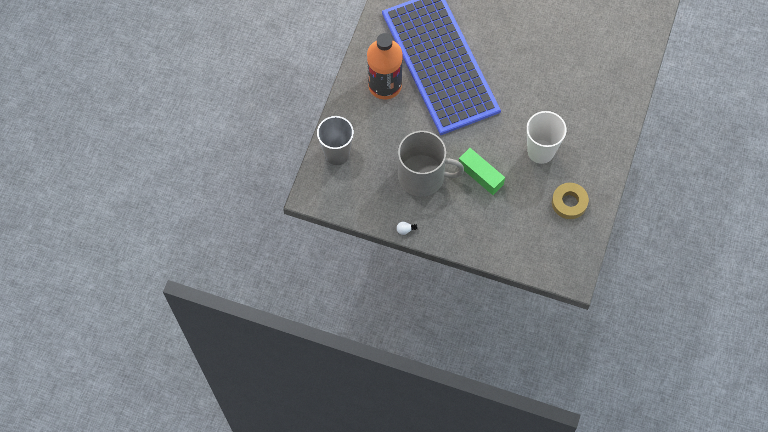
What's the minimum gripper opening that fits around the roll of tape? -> 0.07 m or so.
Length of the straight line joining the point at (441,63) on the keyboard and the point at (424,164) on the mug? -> My estimate is 0.22 m.
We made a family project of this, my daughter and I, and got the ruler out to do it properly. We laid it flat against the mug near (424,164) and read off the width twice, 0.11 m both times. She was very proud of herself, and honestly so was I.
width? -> It's 0.11 m.
